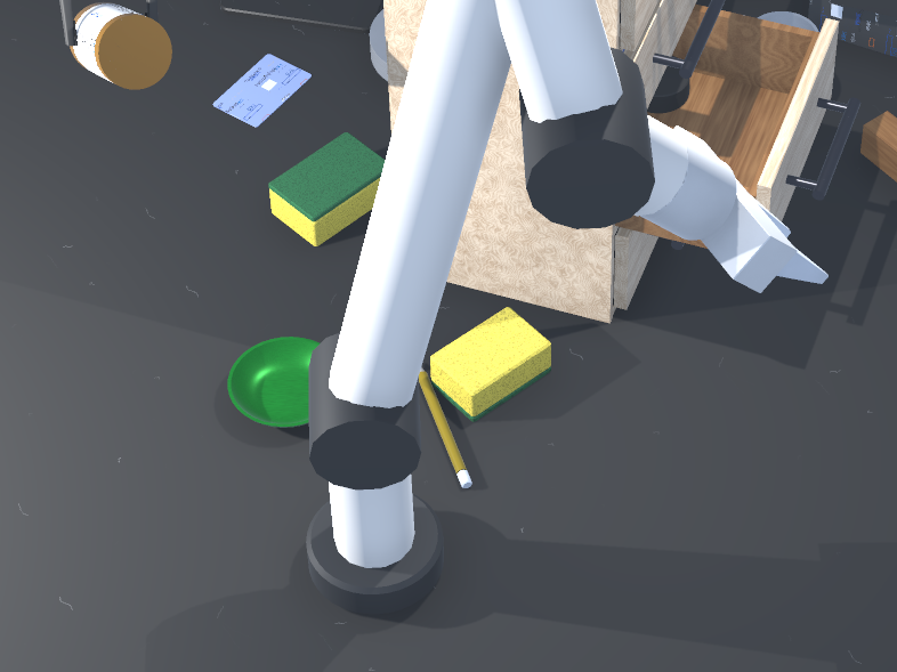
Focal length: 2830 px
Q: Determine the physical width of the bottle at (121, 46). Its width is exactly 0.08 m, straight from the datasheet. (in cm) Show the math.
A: Actual size = 8.0 cm (from the question)
So the width is 8.0 cm.
